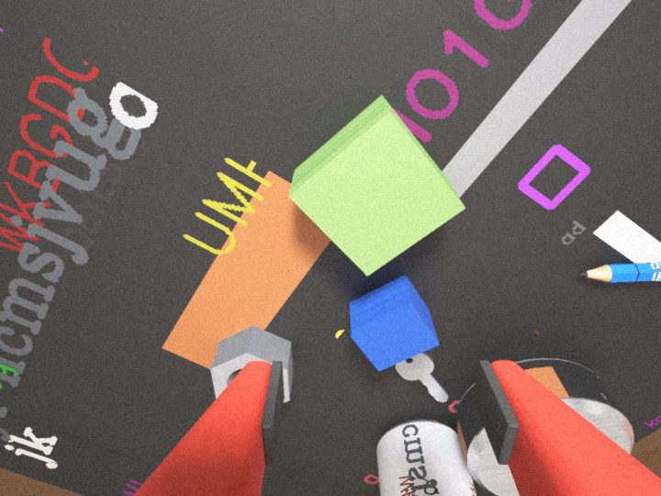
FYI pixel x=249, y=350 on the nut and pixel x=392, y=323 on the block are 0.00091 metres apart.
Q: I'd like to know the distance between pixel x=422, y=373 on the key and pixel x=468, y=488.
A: 0.063 metres
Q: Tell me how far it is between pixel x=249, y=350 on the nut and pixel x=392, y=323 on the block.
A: I think there's been a mix-up: it looks like 0.072 metres, not 0.00091 metres.
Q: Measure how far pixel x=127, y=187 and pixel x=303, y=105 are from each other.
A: 0.086 metres
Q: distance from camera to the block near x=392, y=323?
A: 0.192 metres
